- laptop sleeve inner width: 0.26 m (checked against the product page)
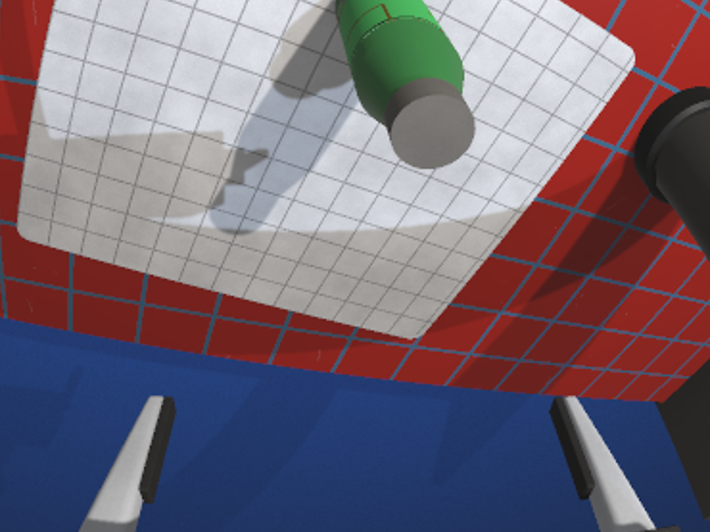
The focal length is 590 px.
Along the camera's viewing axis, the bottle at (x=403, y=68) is 0.2 m out.
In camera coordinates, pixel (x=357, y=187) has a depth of 0.37 m.
